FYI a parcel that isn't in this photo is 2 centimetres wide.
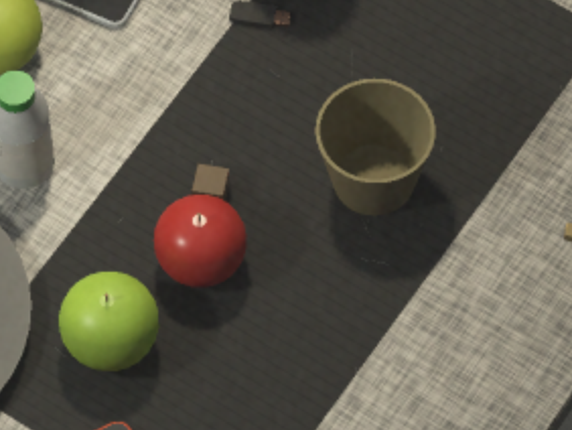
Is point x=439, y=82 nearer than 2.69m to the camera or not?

no

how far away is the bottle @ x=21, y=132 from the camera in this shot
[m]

roughly 3.11m

